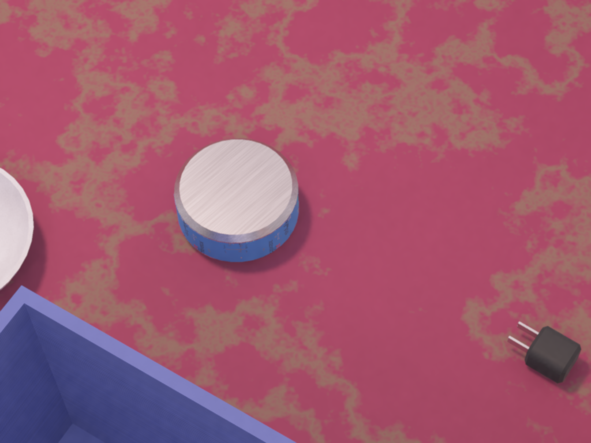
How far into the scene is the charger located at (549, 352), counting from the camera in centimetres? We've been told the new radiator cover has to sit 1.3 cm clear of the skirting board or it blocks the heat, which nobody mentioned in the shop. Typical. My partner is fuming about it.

86.1 cm

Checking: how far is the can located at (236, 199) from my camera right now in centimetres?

90.9 cm

